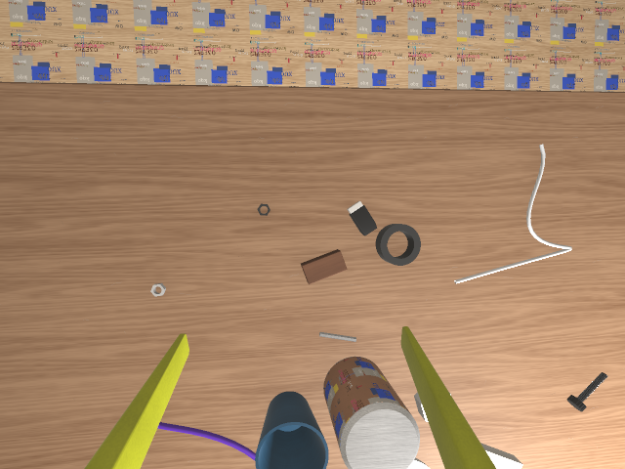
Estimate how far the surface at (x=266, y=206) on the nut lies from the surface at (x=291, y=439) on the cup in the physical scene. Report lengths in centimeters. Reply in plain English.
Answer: roughly 26.7 cm
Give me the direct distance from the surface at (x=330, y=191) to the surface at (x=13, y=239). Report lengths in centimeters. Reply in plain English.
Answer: My estimate is 34.4 cm.
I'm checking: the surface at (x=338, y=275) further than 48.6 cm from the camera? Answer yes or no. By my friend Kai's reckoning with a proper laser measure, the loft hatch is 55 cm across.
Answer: no
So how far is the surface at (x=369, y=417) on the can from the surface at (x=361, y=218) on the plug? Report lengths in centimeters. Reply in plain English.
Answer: My estimate is 20.2 cm.
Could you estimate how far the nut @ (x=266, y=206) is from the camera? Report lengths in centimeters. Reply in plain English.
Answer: Maybe 38.9 cm.
